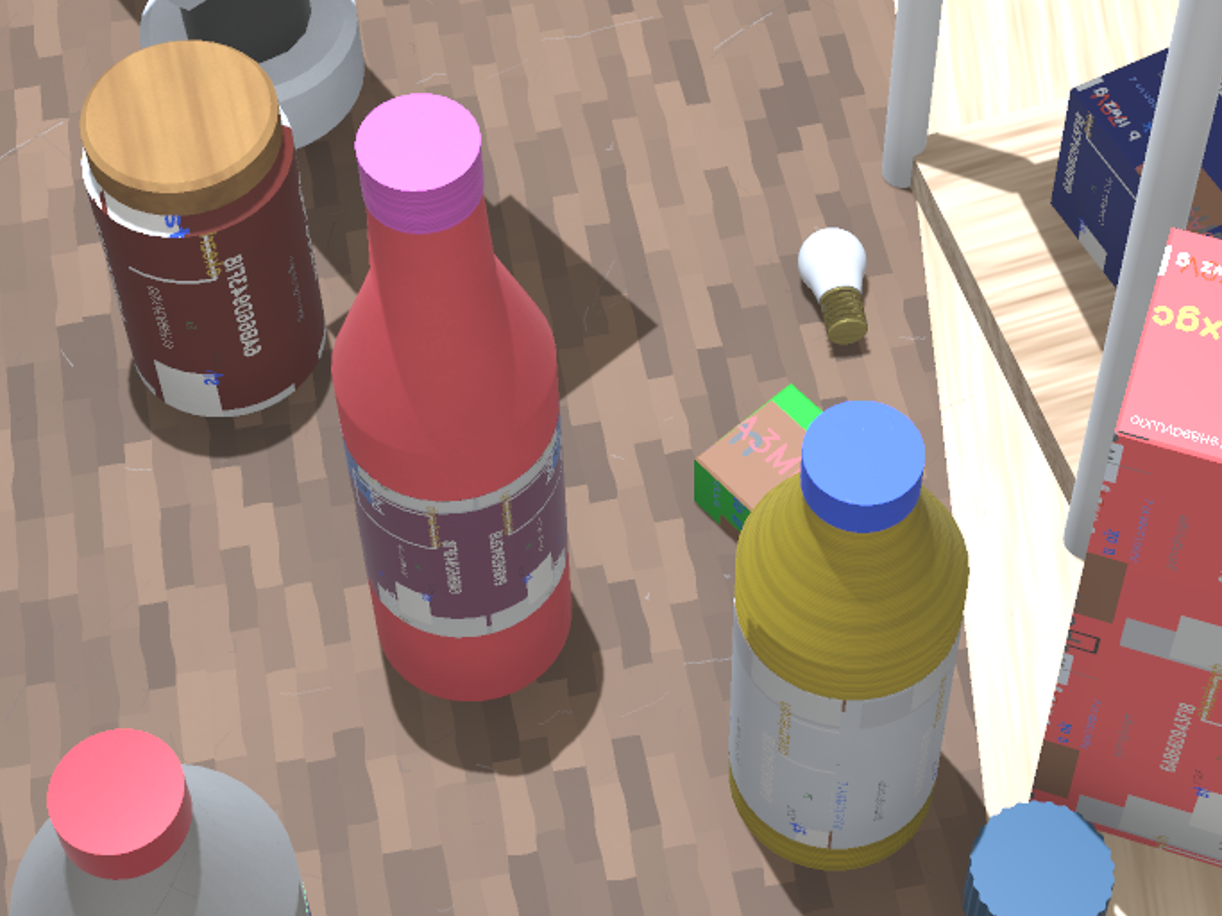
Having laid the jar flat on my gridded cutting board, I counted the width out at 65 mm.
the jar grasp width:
65 mm
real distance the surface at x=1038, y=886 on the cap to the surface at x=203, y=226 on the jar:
323 mm
